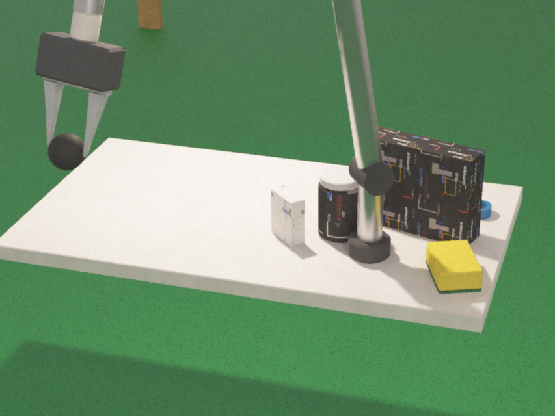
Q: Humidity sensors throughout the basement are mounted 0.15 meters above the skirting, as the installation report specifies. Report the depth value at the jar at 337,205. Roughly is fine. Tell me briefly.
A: I'd say 2.1 meters.
